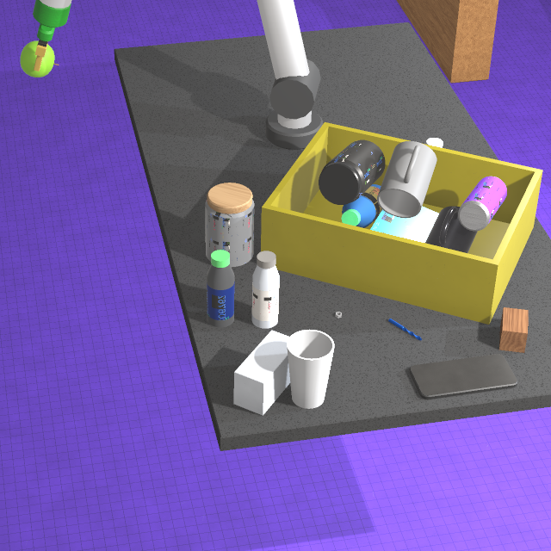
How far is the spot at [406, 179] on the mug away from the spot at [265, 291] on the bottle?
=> roughly 0.33 m
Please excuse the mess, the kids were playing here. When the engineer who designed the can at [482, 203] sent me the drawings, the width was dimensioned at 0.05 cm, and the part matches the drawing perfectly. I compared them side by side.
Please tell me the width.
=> Roughly 0.05 m. The 0.05 cm figure must have the wrong number or unit.
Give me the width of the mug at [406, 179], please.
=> roughly 0.07 m
